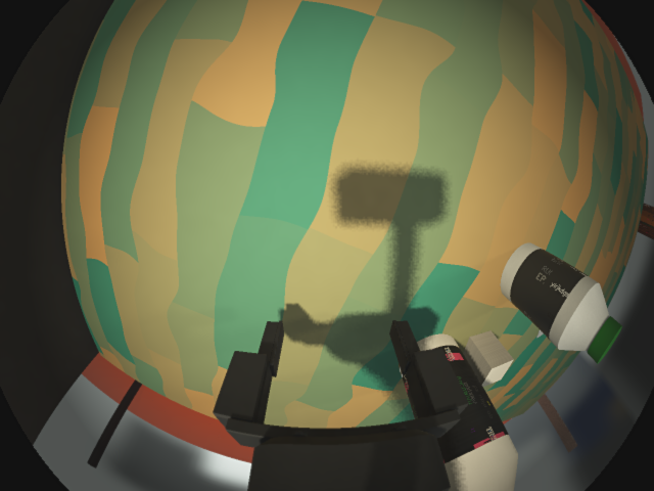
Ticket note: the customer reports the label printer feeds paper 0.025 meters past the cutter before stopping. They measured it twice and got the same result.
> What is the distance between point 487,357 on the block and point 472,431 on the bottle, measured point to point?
approx. 0.086 meters
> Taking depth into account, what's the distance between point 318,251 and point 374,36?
approx. 0.145 meters
